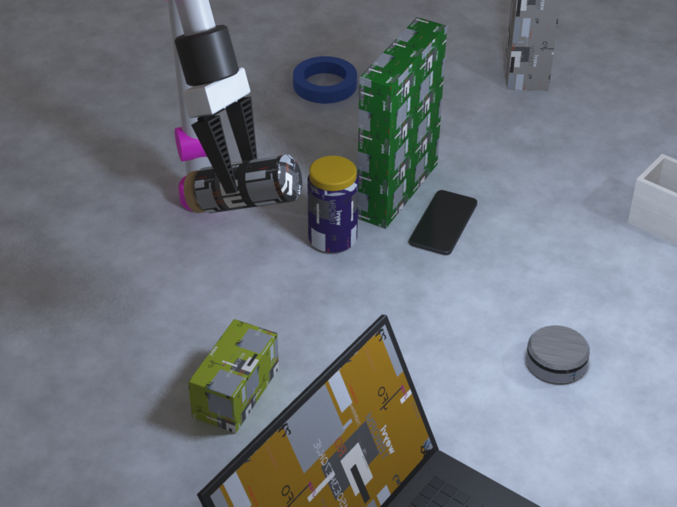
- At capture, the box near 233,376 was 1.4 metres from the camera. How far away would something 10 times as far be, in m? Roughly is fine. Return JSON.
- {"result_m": 14}
